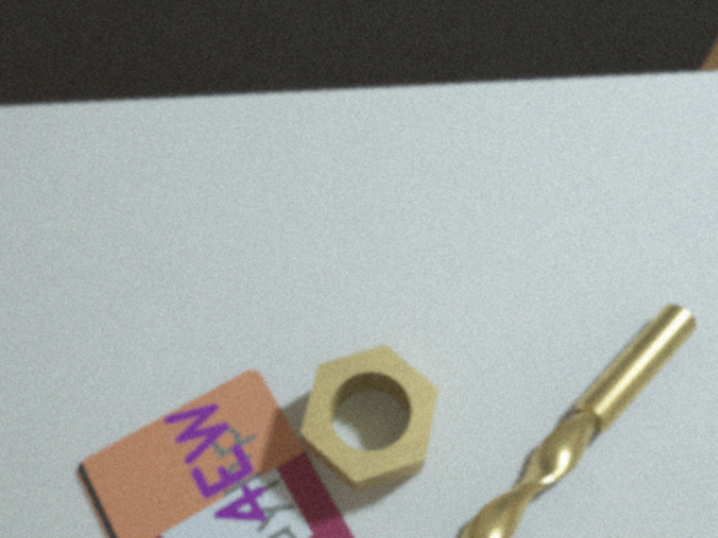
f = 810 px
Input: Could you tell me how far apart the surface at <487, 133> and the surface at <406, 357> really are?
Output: 8.1 centimeters.
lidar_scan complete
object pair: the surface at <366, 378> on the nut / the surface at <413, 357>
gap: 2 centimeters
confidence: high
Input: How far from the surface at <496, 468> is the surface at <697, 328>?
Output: 7.3 centimeters.
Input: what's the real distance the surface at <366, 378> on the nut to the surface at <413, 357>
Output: 2 centimeters.
